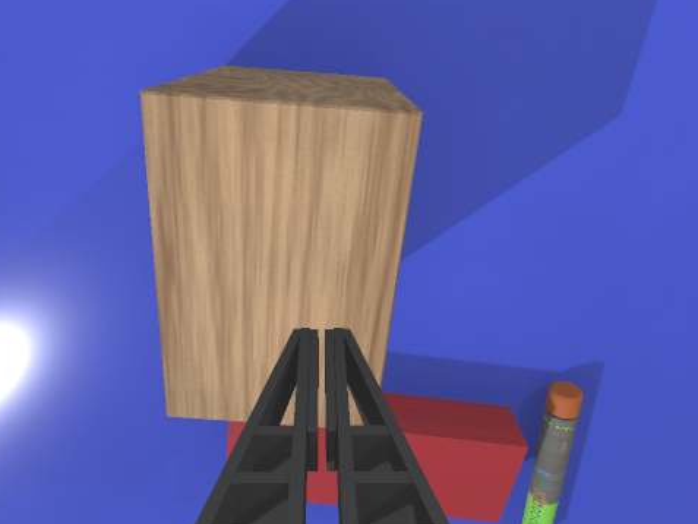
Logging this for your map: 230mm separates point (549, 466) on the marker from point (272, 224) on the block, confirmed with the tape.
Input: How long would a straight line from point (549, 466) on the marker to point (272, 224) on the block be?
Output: 230mm
